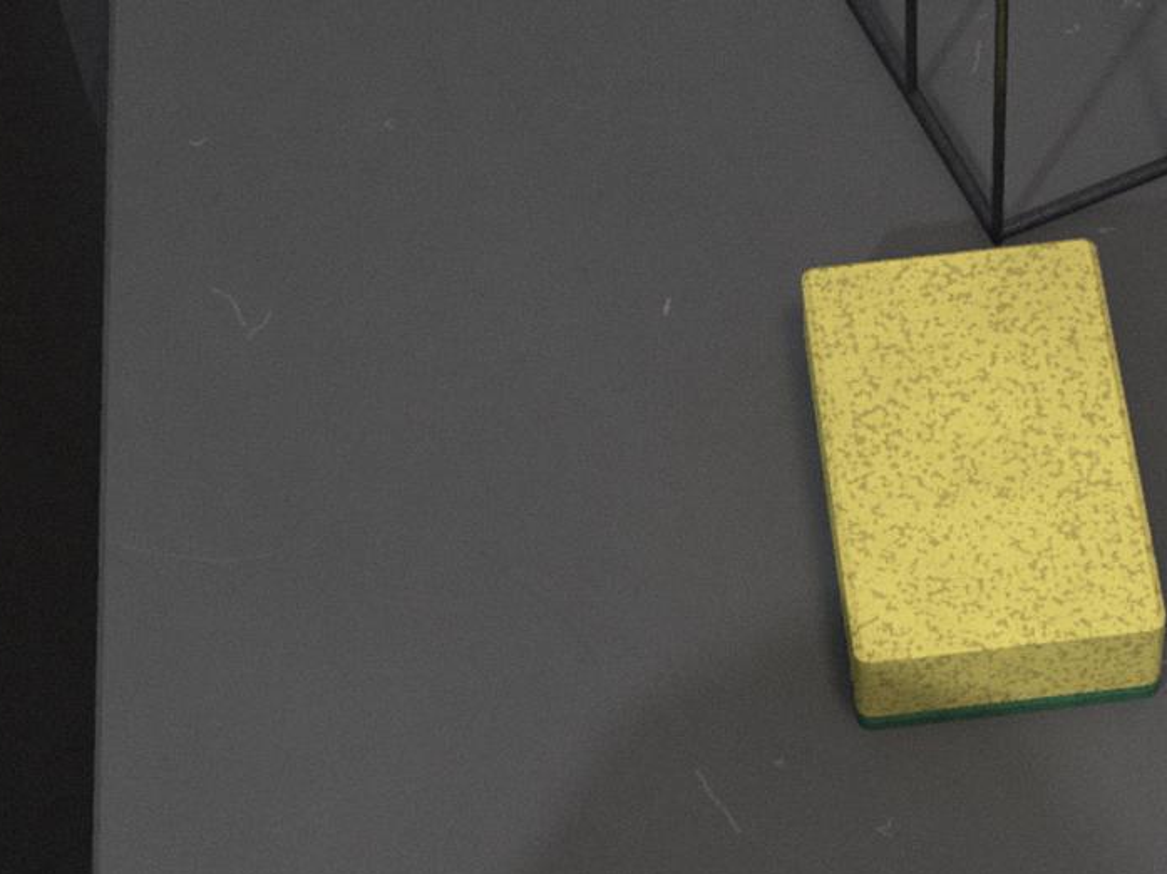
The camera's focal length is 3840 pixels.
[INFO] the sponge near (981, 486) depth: 91.9 cm
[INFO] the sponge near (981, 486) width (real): 7.5 cm
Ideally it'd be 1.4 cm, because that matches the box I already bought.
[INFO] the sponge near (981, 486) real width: 7.5 cm
